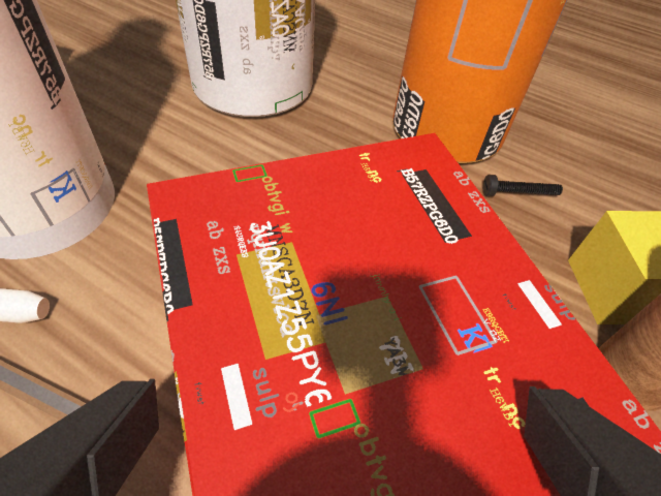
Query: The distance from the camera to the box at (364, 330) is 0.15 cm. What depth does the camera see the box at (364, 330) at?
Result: Roughly 0.152 m. The 0.15 cm figure must have the wrong number or unit.
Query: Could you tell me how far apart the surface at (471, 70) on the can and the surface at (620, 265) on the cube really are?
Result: About 0.105 m
